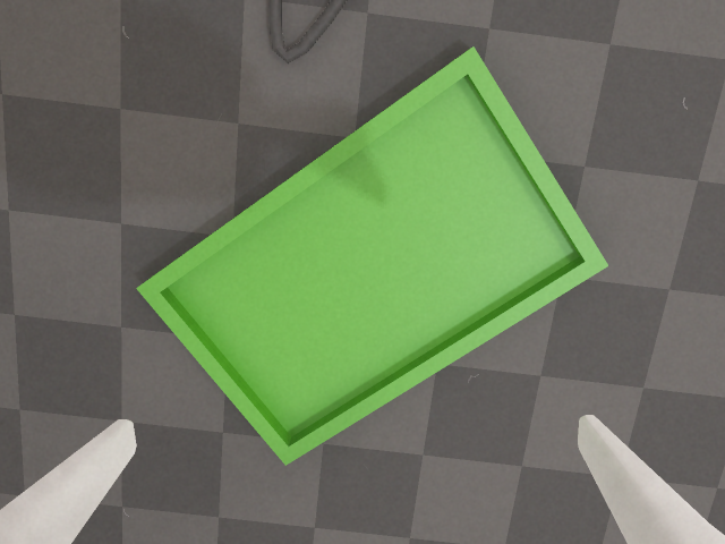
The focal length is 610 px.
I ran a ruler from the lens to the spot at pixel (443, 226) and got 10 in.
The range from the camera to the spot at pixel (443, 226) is 10 in.
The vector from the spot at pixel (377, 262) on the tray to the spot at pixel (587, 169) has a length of 4 in.
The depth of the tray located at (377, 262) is 10 in.
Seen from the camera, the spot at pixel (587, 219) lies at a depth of 10 in.
